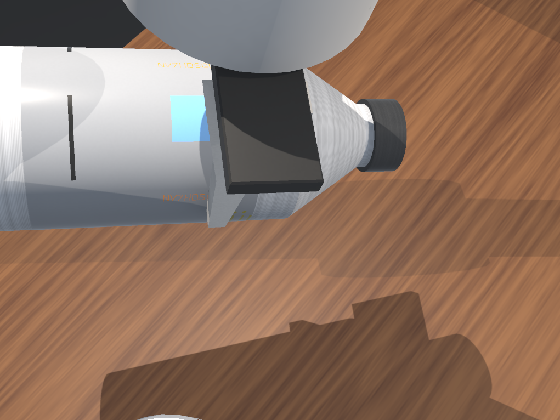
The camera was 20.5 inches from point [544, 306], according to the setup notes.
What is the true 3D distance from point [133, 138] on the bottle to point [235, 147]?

about 3.4 inches

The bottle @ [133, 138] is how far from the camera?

about 10.4 inches

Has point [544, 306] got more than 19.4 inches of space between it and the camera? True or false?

true

